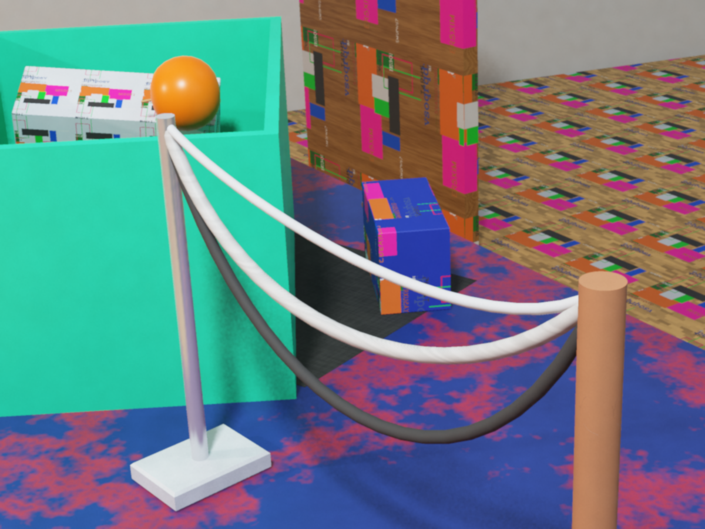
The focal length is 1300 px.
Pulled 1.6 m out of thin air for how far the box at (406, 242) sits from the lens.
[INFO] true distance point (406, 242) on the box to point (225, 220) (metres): 0.224
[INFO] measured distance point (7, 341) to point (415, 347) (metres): 0.43
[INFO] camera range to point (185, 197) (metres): 0.837
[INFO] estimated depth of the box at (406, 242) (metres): 1.148
